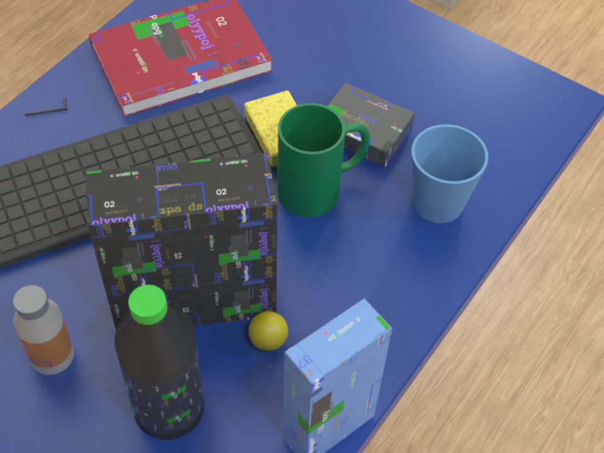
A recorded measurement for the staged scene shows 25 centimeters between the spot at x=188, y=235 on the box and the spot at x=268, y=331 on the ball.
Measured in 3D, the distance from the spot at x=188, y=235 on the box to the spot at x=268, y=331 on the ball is 25 centimeters.
